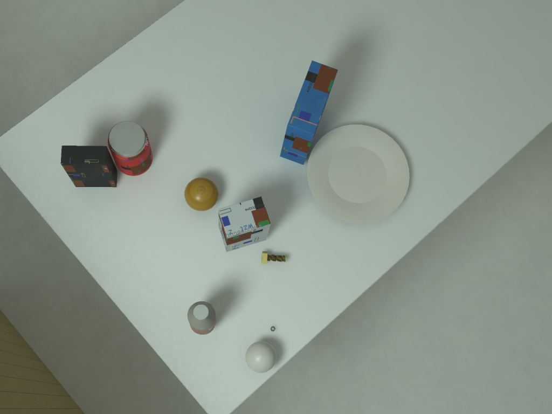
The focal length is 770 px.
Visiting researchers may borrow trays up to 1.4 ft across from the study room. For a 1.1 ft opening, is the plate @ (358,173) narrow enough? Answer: Yes
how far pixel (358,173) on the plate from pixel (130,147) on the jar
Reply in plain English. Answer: Measured in 3D, the distance from pixel (358,173) on the plate to pixel (130,147) on the jar is 1.7 ft.
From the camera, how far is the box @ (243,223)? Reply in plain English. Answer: Along the camera's viewing axis, the box @ (243,223) is 5.2 ft out.
